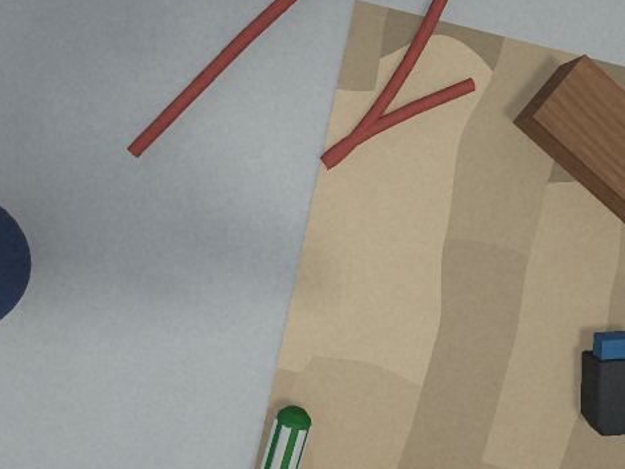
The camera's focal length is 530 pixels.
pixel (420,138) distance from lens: 22.4 cm
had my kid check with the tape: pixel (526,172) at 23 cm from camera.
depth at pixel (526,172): 23 cm
